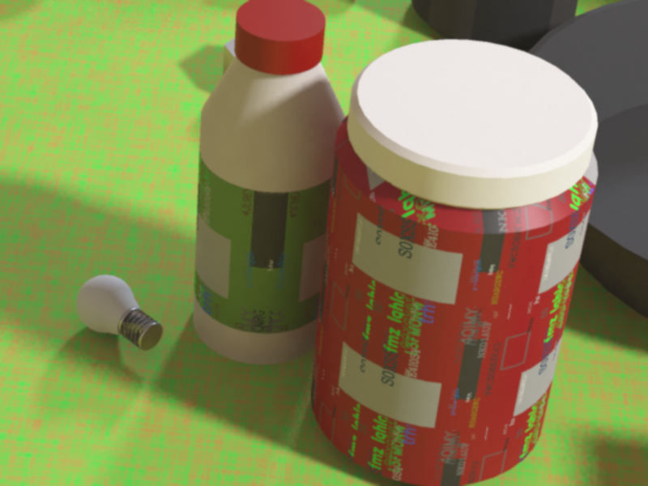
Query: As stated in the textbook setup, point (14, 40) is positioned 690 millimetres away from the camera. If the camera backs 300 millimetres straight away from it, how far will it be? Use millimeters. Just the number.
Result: 990
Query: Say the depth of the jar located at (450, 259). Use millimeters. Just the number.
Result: 443
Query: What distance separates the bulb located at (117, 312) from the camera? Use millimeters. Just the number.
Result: 534
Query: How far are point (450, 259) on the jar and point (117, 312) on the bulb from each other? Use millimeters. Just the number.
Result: 138
